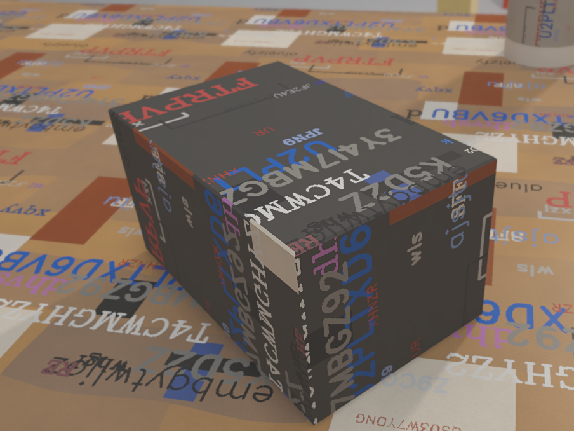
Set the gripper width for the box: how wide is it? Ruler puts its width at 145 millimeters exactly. 145 millimeters
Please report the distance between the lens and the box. 177 millimeters
